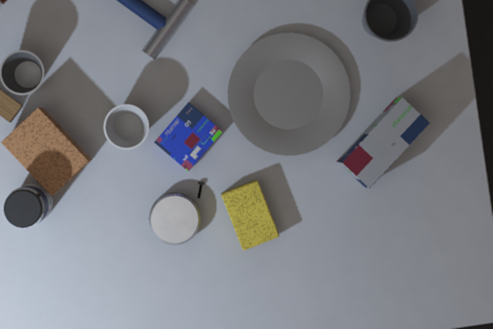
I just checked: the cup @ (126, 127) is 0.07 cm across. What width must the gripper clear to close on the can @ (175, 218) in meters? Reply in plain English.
The can @ (175, 218): about 0.08 m.
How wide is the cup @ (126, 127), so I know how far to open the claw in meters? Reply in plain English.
About 0.07 m, going by the photo. Is 0.07 cm a typo?
